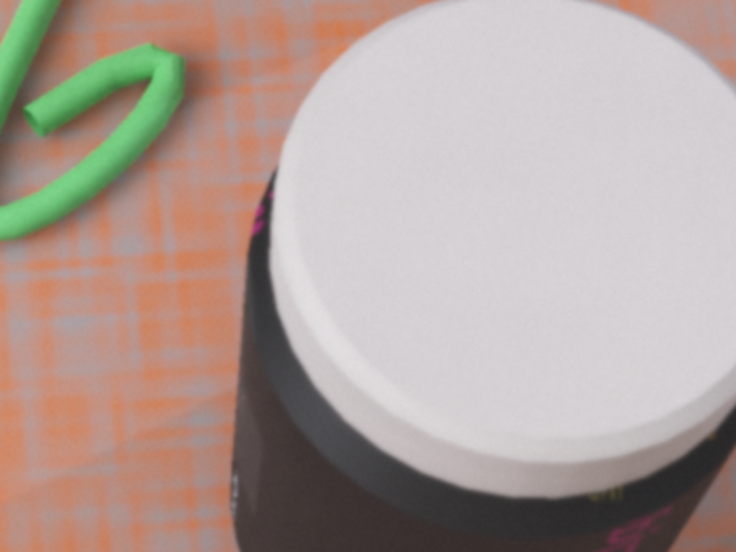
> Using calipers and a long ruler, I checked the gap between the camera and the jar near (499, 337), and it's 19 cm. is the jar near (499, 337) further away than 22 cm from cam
no
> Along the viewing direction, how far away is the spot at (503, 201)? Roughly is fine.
20 cm
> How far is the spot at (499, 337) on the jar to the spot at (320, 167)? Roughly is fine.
2 cm
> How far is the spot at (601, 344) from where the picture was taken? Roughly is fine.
19 cm
